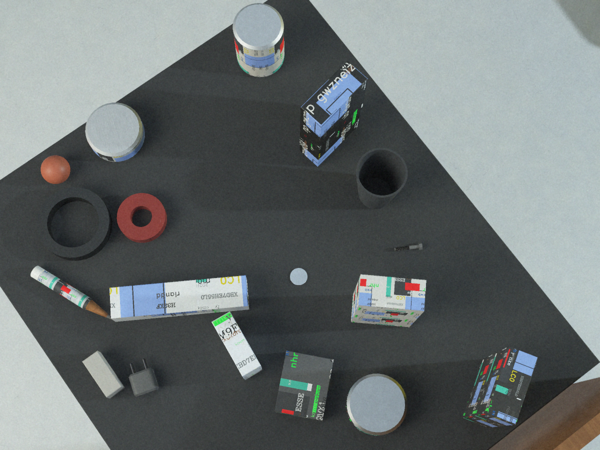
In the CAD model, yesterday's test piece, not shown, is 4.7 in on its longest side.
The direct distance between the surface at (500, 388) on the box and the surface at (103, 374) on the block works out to 21.6 in.
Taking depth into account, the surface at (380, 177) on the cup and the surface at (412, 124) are 39.6 in apart.
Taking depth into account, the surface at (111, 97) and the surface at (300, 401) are 51.7 in apart.
